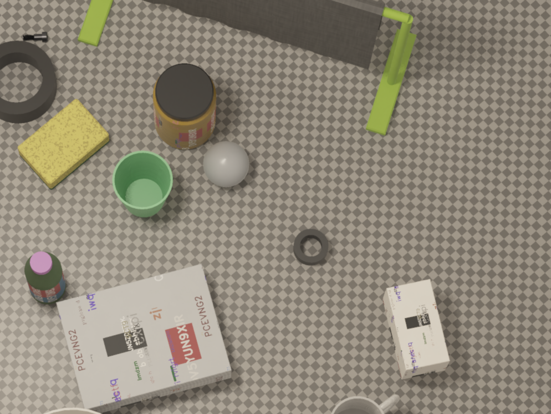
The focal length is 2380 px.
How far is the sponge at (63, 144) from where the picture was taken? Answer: 344 cm.
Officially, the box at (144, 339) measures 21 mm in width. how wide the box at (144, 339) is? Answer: About 21 cm, going by the photo. Is 21 mm a typo?
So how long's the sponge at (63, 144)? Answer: 12 cm.
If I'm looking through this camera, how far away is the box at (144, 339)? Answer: 335 cm.
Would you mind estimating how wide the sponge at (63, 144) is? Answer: 8 cm.
